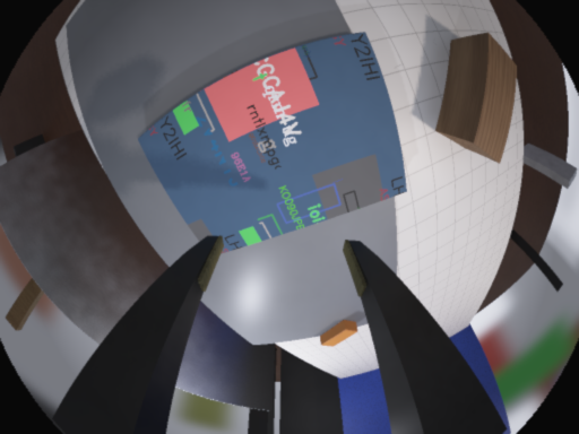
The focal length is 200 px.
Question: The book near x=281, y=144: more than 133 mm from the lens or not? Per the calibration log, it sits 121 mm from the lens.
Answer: no

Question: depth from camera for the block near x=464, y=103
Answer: 85 mm

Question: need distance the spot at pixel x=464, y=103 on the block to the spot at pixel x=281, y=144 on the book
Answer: 145 mm

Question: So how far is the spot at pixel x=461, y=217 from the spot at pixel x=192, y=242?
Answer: 303 mm

